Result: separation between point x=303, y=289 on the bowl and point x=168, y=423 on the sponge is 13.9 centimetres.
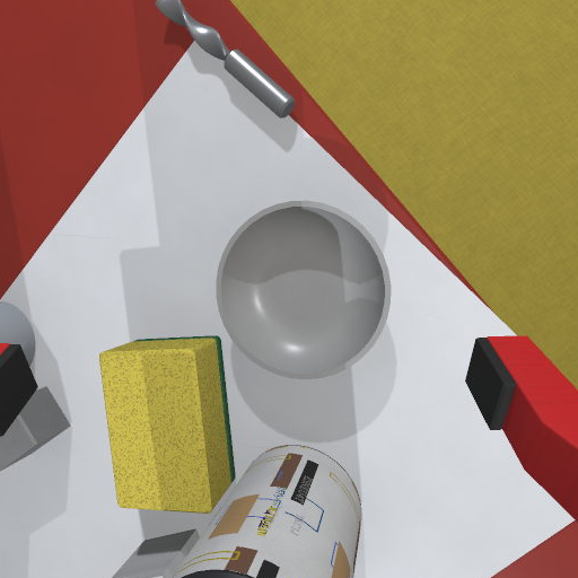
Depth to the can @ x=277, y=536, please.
23.3 centimetres.

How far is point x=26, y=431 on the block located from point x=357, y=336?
28.5 centimetres.

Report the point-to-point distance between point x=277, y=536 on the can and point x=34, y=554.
33.4 centimetres.

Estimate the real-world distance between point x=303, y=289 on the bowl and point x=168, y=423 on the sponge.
13.9 centimetres.

